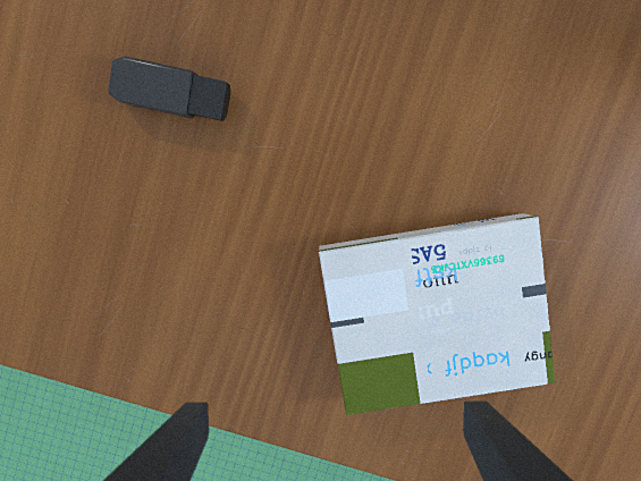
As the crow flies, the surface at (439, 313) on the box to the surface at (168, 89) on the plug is 17.5 centimeters.
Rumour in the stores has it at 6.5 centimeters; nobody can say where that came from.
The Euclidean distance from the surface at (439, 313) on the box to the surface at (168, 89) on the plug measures 17.5 centimeters.
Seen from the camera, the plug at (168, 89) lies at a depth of 25.1 centimeters.
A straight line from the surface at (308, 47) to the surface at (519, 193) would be 13.5 centimeters long.
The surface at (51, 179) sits 27.6 centimeters from the camera.
